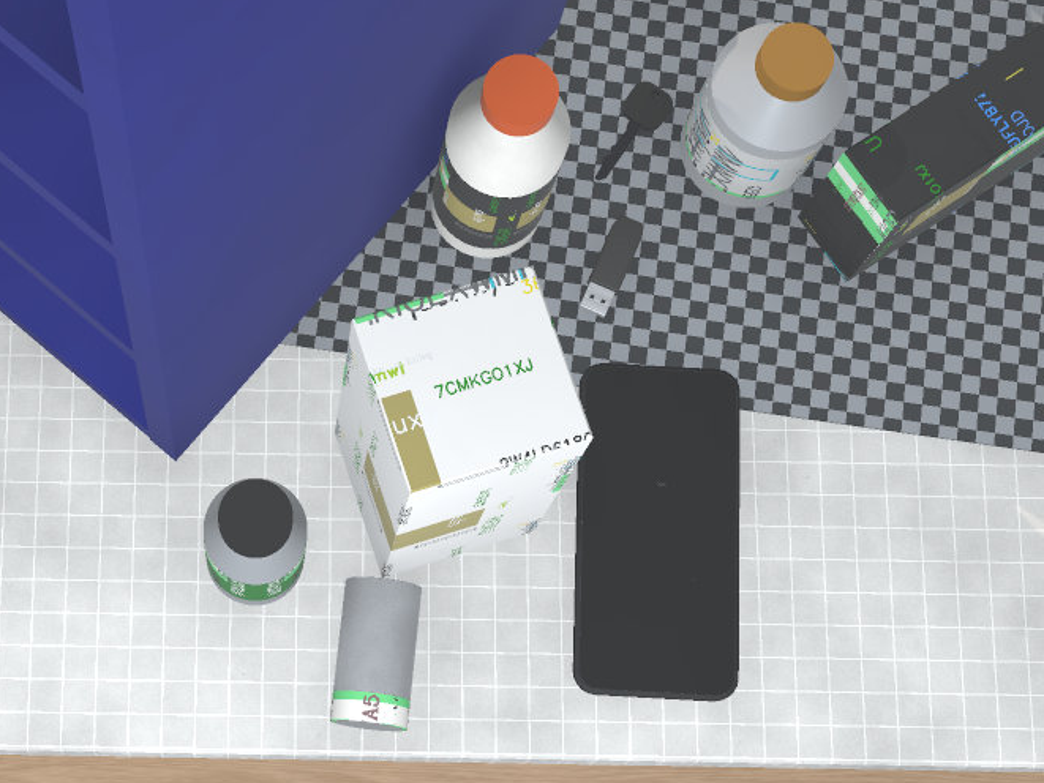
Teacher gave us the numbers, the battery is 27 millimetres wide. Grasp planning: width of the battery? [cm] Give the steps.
Real span = 2.7 cm (your figure)
Answer: 2.7 cm
